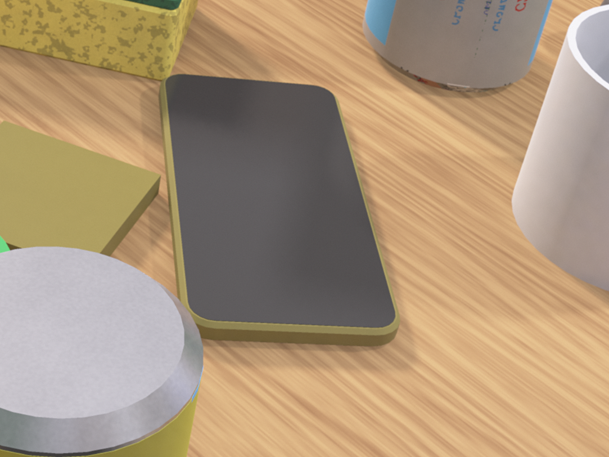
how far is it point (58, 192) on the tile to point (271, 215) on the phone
7.6 cm
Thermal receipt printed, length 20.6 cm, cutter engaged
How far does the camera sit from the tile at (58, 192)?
47.9 cm
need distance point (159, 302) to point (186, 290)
20 cm
